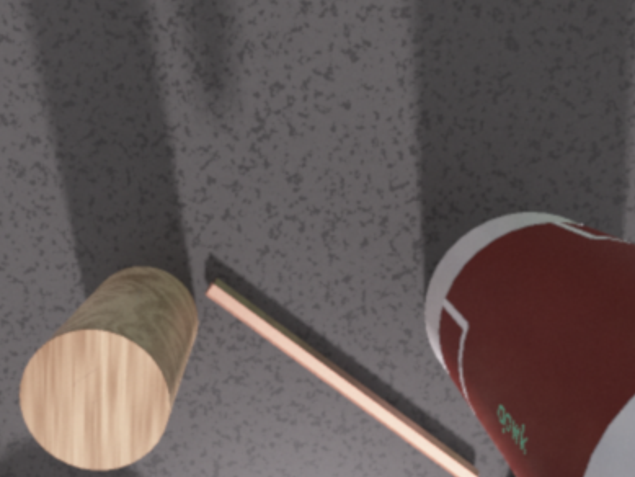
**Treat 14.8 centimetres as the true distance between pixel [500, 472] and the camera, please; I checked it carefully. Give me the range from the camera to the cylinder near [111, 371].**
About 9.6 centimetres

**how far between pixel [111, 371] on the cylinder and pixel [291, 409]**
About 5.4 centimetres

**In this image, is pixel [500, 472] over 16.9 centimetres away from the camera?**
No

